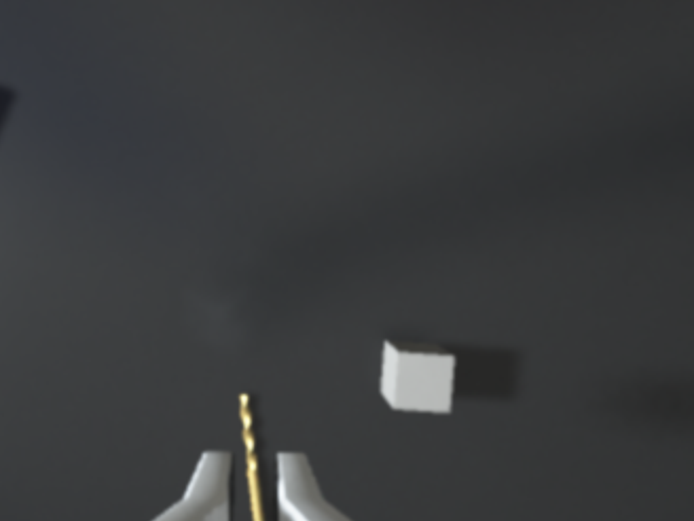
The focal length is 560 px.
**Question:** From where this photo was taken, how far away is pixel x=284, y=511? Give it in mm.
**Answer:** I'd say 113 millimetres.

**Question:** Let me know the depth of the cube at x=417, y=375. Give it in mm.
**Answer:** The camera is 217 millimetres from the cube at x=417, y=375.

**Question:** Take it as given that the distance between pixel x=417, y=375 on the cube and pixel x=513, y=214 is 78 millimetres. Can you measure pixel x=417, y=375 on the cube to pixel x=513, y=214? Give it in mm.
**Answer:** 78 millimetres, going by the figure you gave.

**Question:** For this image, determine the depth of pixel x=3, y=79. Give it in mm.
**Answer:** The depth is 205 millimetres.

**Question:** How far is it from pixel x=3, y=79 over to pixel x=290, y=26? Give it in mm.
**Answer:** Straight line: 118 millimetres.

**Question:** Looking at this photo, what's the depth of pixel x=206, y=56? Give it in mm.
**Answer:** That's 217 millimetres.

